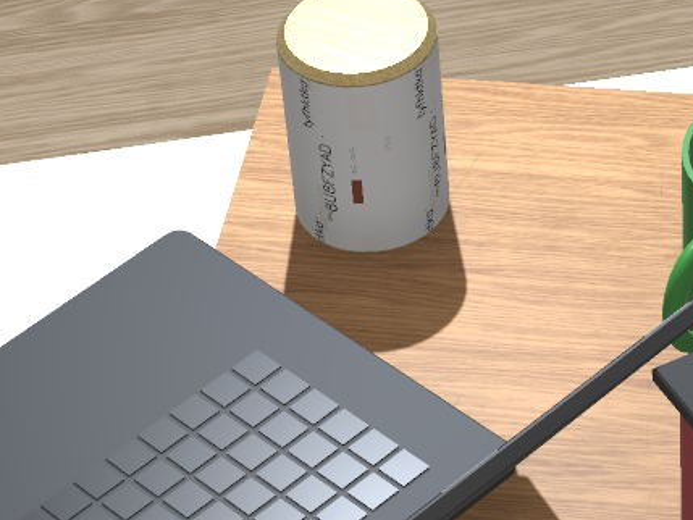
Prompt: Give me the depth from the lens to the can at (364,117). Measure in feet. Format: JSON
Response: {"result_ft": 5.1}

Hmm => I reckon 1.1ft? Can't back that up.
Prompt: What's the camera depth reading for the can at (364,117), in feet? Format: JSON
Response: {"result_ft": 5.1}

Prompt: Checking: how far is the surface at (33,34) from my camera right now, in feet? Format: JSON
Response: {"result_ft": 10}

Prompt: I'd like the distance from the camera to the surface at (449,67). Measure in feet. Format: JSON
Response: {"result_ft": 9.7}

